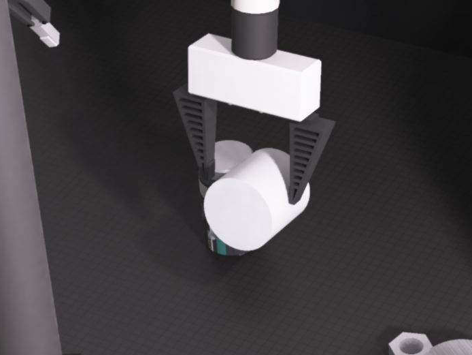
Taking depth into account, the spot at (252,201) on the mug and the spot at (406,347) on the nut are 0.22 m apart.
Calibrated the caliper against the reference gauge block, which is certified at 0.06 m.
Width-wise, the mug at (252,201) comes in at 0.07 m.
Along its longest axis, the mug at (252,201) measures 0.11 m.
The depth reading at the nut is 1.78 m.
